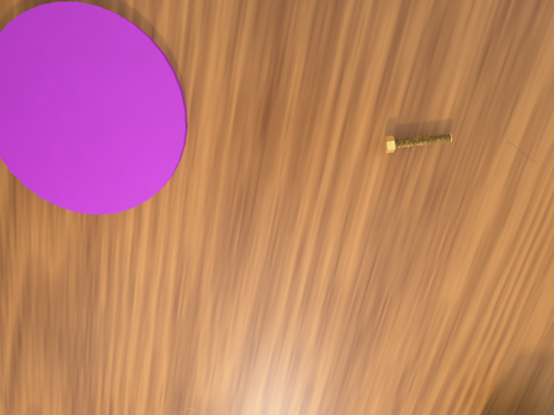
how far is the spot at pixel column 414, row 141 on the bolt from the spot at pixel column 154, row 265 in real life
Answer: 13.4 cm
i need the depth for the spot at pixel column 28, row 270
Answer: 20.4 cm
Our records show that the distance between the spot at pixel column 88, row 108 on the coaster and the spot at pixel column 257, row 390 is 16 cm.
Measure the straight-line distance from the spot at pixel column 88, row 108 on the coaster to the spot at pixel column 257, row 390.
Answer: 16 cm
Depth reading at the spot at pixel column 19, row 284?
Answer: 20.1 cm
